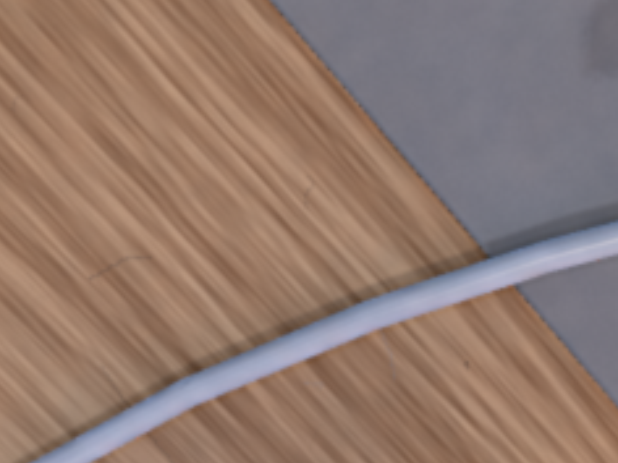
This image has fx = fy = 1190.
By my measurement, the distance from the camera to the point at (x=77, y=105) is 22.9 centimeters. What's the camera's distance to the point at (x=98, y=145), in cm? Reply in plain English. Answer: 23.1 centimeters.
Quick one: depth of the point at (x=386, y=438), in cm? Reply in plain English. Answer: 24.5 centimeters from the camera.
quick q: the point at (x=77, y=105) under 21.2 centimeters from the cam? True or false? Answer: false
